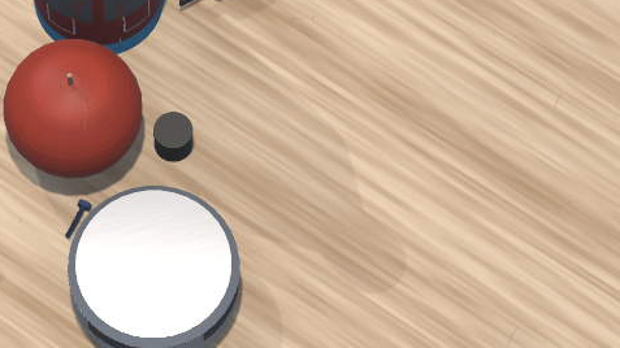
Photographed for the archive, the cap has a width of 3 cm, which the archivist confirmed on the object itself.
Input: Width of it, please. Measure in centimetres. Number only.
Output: 3
